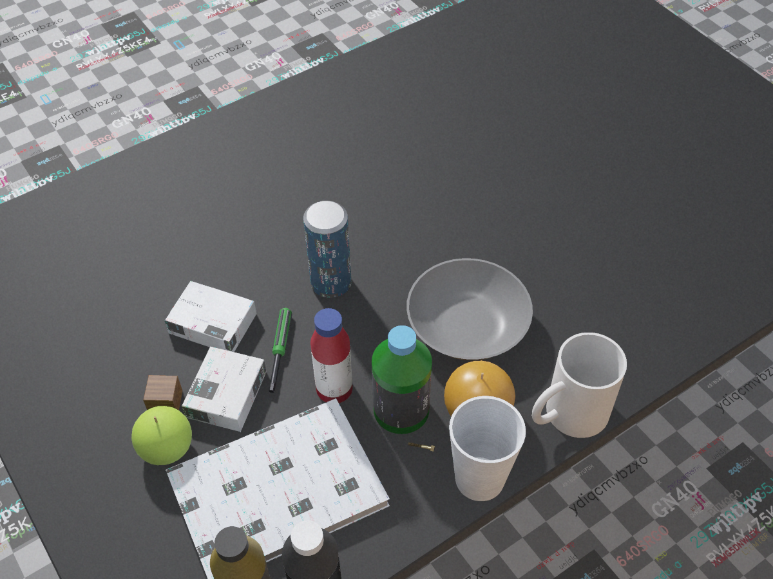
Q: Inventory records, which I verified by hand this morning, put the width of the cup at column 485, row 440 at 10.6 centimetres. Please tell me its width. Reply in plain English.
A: It's 10.6 centimetres, as stated.
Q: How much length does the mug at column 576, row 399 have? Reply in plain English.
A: 17 centimetres.
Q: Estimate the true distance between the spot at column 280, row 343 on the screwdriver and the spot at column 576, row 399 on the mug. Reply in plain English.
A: Straight line: 50 centimetres.
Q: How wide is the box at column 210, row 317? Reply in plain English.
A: 13.1 centimetres
